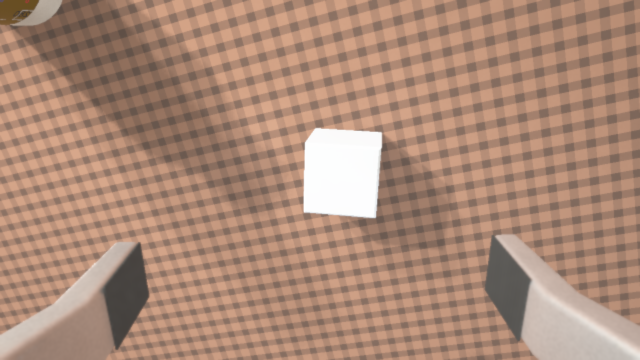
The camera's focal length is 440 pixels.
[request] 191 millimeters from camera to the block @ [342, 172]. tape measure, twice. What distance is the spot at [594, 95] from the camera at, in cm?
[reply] about 19.8 cm
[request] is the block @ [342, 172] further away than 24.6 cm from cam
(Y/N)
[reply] N
